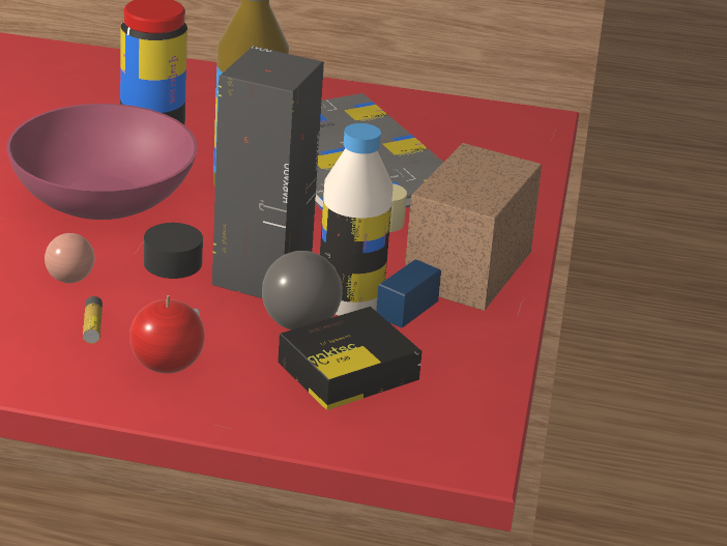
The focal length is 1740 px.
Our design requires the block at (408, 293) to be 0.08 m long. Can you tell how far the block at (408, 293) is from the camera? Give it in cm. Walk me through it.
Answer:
Real size ≈ 6.5 cm
Edges: (380, 313), (440, 269)
Size in pixels = √((440 − 380)² + (313 − 269)²) = 74 px
Distance = focal length × real size ÷ size in pixels = 1740 × 6.5 ÷ 74 = 152.8 cm
